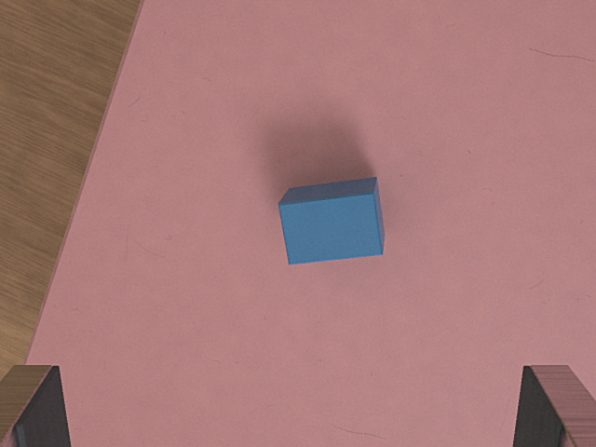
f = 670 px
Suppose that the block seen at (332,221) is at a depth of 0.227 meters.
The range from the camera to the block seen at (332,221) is 0.227 meters.
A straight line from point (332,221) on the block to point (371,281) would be 0.042 meters long.
